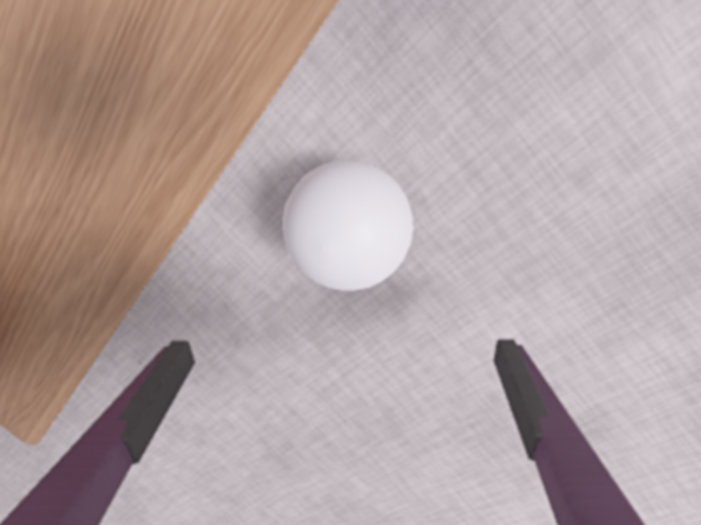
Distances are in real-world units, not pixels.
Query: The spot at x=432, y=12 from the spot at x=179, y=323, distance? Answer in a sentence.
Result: As the crow flies, the spot at x=432, y=12 to the spot at x=179, y=323 is 0.175 m.
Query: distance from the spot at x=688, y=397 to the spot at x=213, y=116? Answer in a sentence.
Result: Taking depth into account, the spot at x=688, y=397 and the spot at x=213, y=116 are 0.211 m apart.
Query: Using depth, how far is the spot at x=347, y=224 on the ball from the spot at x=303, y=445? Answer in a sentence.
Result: The direct distance between the spot at x=347, y=224 on the ball and the spot at x=303, y=445 works out to 0.151 m.
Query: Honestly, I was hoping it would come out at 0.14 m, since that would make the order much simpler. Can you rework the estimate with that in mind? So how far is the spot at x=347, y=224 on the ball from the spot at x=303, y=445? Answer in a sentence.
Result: The straight-line distance between the spot at x=347, y=224 on the ball and the spot at x=303, y=445 is 0.151 m.
